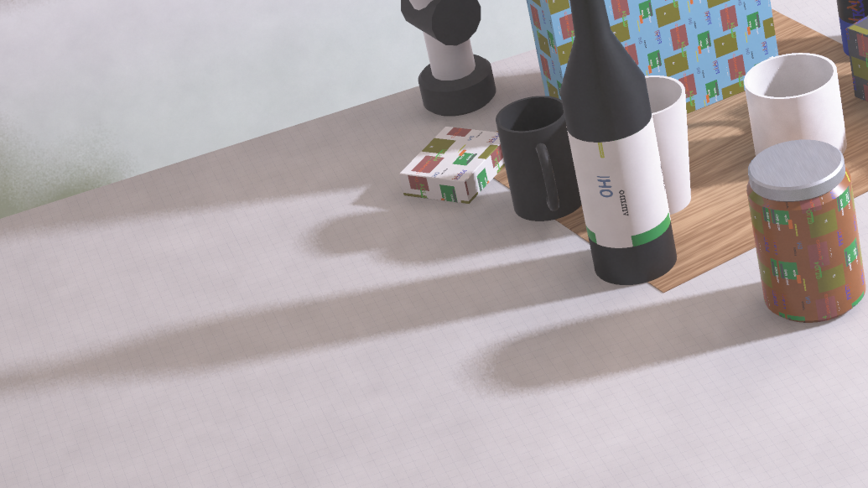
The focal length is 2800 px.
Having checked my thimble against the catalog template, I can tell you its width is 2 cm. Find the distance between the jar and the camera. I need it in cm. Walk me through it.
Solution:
Physical span ≈ 8.7 cm
Endpoints: (754, 238), (856, 224)
Apparent span = sqrt((856 - 754)^2 + (238 - 224)^2) = 103 px
Depth = focal length * physical span / apparent span = 2800 * 8.7 / 103 = 236.5 cm
